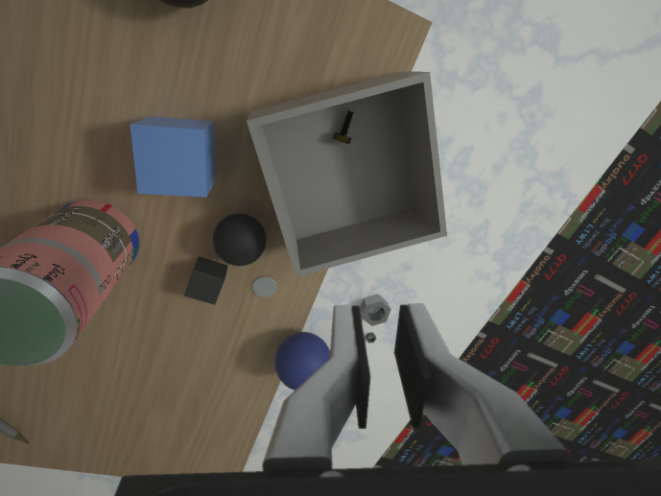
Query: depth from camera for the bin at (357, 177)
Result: approx. 32.1 centimetres
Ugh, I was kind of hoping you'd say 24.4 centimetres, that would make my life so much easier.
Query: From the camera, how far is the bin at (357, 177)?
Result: approx. 32.1 centimetres
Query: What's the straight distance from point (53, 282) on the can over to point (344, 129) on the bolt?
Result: approx. 21.4 centimetres
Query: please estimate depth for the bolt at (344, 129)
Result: approx. 29.4 centimetres
